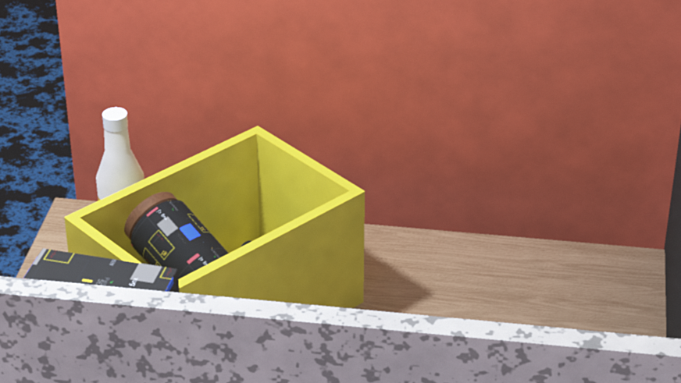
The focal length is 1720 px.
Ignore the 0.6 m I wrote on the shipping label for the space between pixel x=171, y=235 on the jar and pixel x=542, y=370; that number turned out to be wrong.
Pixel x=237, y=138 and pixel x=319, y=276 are 0.2 m apart.
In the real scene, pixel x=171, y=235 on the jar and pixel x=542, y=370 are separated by 0.8 m, point to point.
